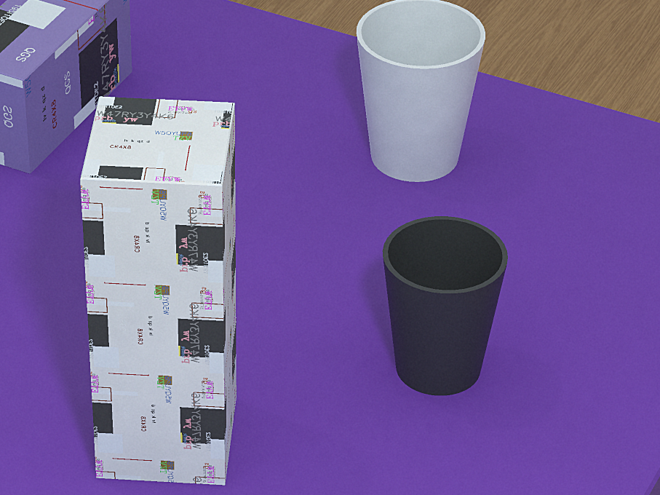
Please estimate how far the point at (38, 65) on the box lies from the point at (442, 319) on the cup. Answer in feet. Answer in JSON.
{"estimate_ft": 1.1}
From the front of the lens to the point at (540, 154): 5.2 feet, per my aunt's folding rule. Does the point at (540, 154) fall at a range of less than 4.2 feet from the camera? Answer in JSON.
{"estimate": false}
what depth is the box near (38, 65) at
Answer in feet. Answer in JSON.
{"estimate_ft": 5}
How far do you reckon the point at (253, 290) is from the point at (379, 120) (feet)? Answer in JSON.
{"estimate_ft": 0.5}
